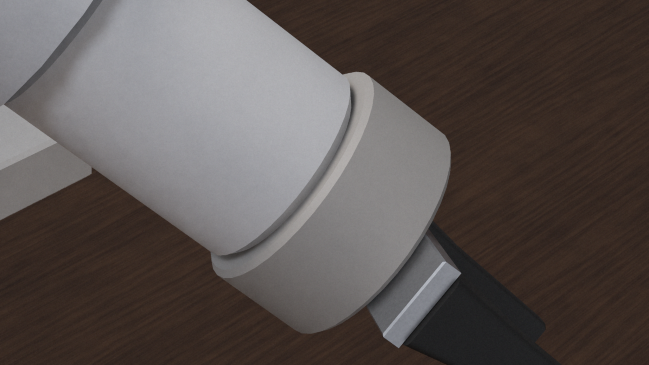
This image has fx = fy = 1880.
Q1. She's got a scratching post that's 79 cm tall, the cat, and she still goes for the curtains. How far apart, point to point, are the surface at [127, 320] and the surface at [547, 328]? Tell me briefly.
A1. I get 46.7 cm.

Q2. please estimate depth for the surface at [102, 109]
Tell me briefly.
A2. The surface at [102, 109] sits about 44.9 cm away.

